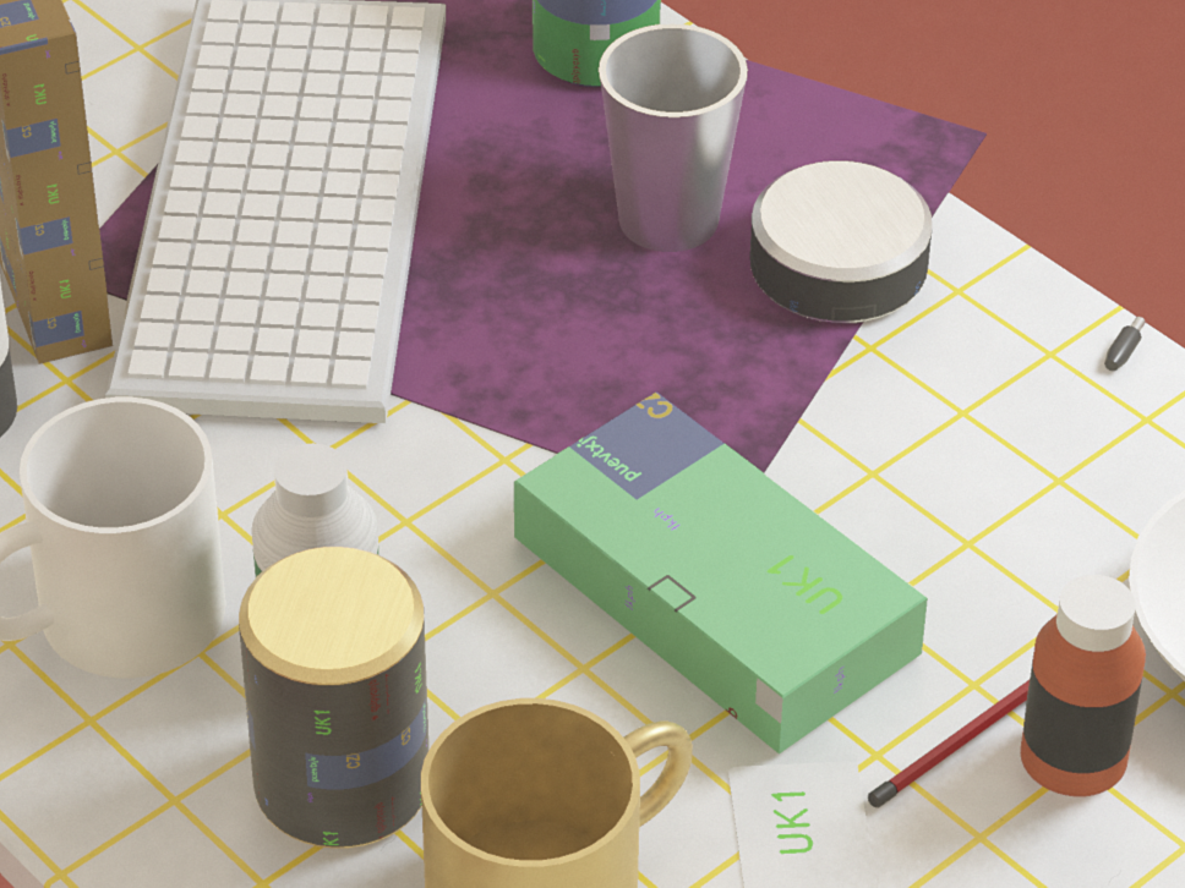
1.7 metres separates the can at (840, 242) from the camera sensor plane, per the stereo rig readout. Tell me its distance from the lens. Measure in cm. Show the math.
Depth = 170.0 cm (your figure)
There's nothing to calculate: the depth is 170.0 cm.
